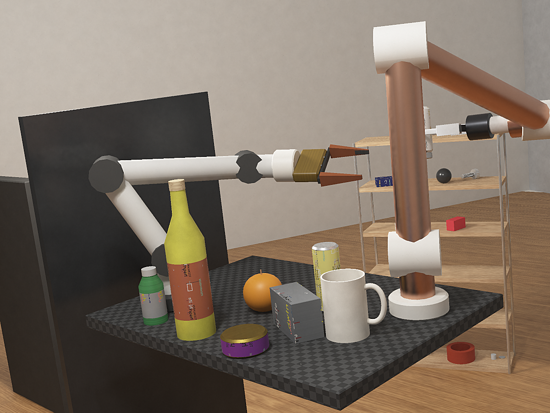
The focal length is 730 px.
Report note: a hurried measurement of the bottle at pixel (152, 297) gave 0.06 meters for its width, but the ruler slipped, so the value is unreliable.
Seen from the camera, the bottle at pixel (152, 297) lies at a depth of 1.48 meters.
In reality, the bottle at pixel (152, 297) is 0.05 meters wide.
